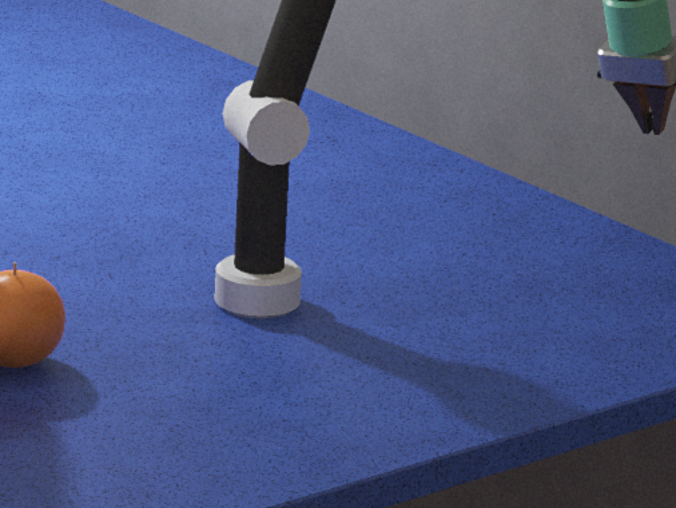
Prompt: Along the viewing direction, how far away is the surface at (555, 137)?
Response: 2.71 metres.

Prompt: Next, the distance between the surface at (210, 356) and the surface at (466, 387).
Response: 0.21 metres.

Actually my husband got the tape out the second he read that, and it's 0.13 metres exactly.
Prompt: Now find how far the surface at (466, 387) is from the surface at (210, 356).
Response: 0.13 metres.

